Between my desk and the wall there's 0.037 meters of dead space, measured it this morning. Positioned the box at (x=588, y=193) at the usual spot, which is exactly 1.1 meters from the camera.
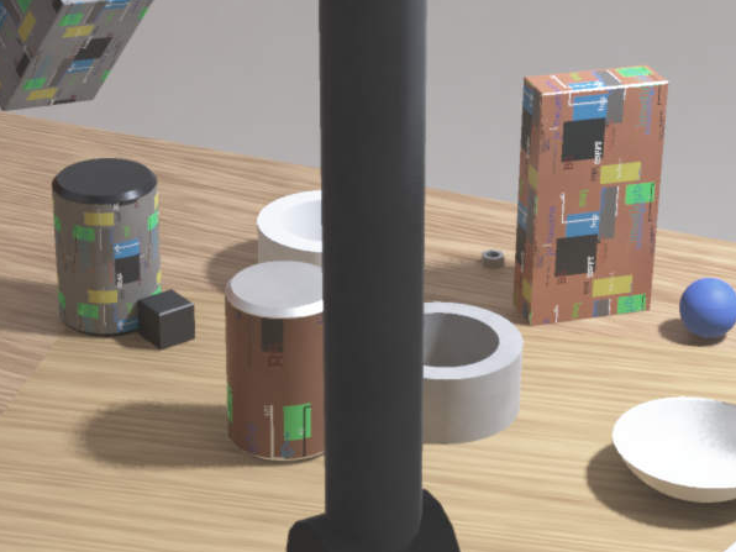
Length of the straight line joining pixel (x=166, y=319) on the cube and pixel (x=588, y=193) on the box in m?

0.247 meters

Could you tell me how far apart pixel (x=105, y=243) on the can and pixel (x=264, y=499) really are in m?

0.198 meters

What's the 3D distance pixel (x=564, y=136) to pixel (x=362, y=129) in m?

0.458 meters

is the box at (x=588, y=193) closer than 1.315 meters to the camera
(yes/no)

Yes

